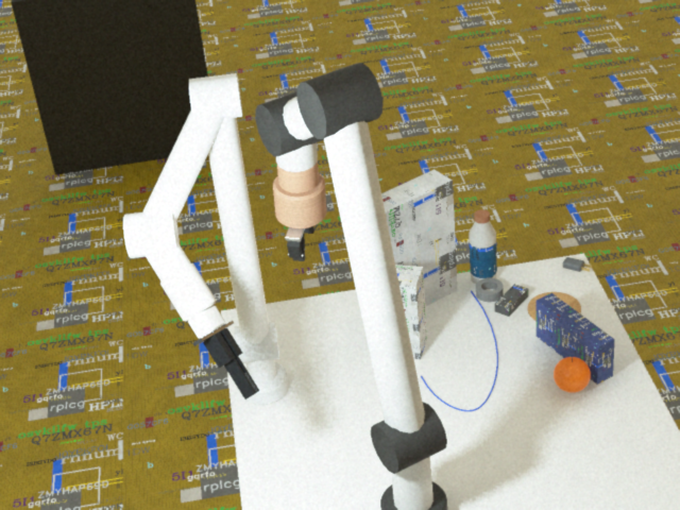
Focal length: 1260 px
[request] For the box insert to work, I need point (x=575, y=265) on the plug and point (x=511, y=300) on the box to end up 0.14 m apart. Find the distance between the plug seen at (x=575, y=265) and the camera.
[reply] 2.52 m.
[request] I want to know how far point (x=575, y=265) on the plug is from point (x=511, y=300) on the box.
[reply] 0.18 m.
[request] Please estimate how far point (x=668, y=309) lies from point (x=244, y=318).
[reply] 1.62 m.
